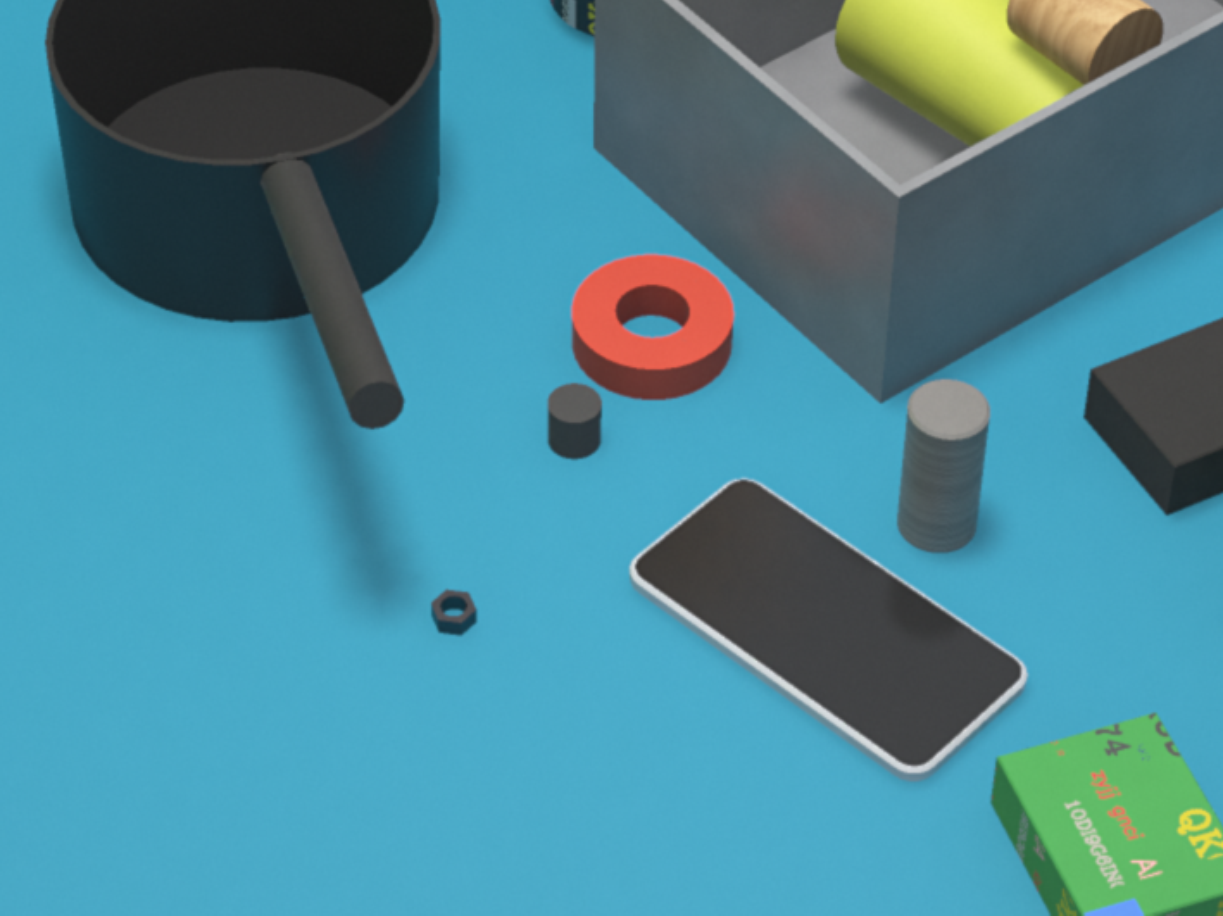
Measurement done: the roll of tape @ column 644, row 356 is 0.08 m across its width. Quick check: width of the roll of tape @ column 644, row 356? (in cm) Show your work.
True span ~ 8.0 cm (given)
There's nothing to calculate: the width is 8.0 cm.
